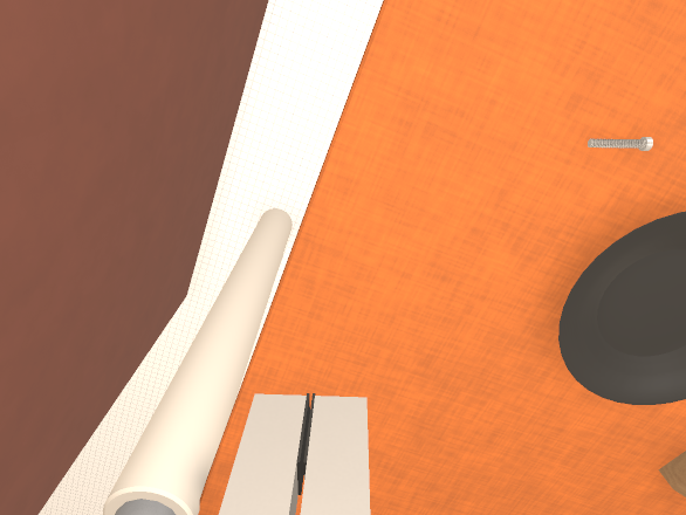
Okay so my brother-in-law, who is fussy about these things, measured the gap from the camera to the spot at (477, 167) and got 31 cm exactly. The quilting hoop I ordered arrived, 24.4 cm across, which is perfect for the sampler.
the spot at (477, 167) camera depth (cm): 31
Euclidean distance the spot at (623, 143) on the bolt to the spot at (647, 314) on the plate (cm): 14.7
